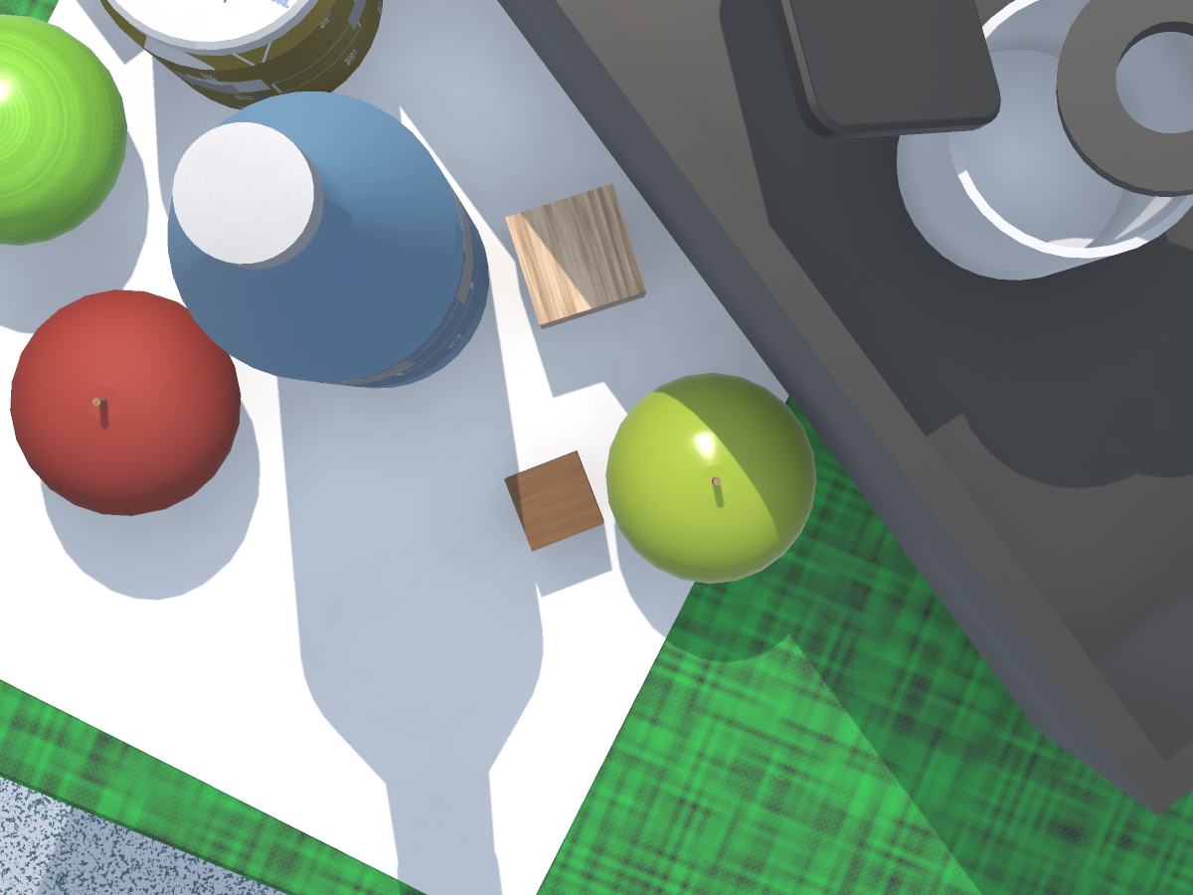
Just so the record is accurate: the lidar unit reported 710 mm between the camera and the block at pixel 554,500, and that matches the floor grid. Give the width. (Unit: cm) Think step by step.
Depth = 71.0 cm (as stated)
Opposite edges: (518, 514), (591, 486)
Span in the image = √((591 - 518)² + (514 - 486)²) = 78 px
Focal length ≈ 2250 px
True span = depth · span in the image / focal length = 71.0 · 78 / 2250 = 2.5 cm
